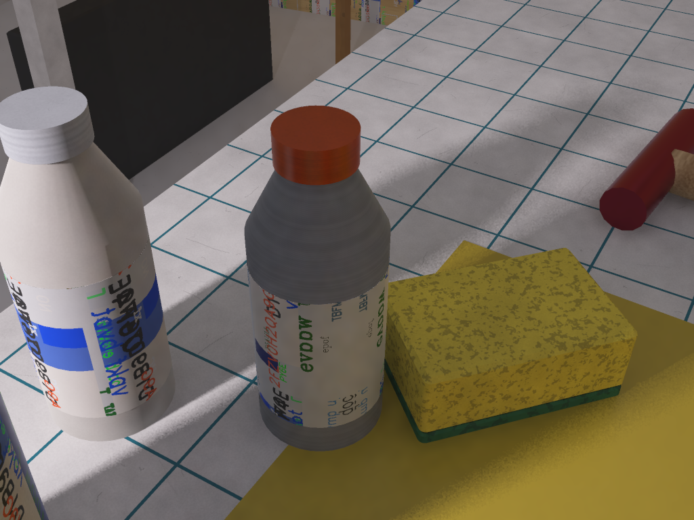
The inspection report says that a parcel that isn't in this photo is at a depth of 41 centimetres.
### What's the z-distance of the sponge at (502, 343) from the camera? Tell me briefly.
About 33.6 centimetres from the camera.

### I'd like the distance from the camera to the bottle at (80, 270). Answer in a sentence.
That's 29 centimetres.

